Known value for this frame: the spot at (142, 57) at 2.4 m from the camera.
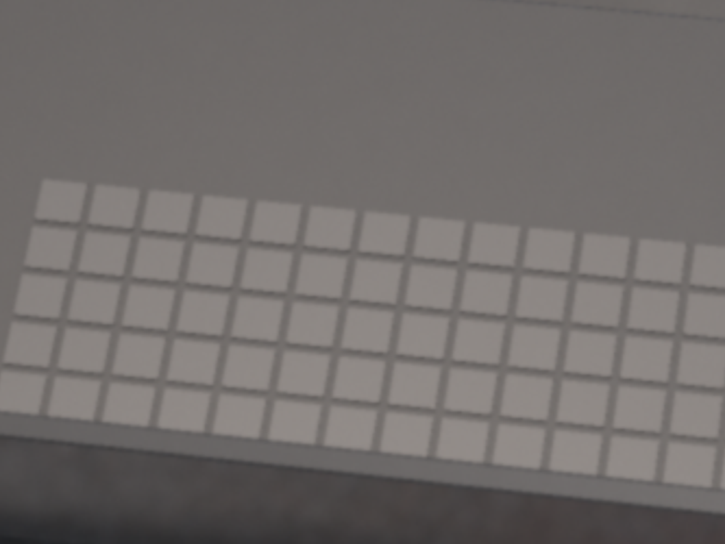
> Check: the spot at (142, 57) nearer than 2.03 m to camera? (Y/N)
N
